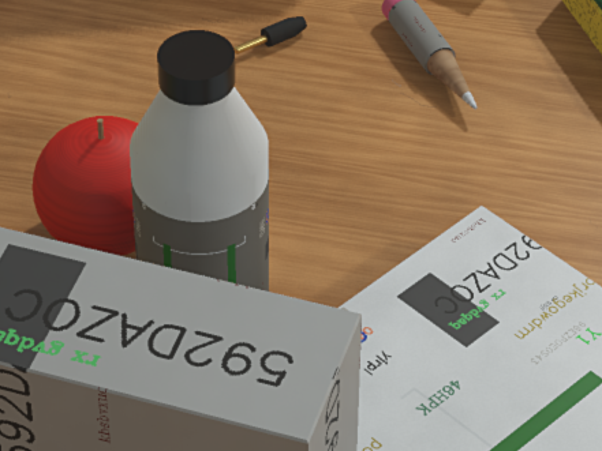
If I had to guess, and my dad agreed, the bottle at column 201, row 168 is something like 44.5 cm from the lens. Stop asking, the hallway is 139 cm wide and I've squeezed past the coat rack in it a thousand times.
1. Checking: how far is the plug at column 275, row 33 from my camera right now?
110.7 cm.
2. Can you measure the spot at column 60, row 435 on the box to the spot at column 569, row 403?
23.5 cm.
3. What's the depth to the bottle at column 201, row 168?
87.9 cm.
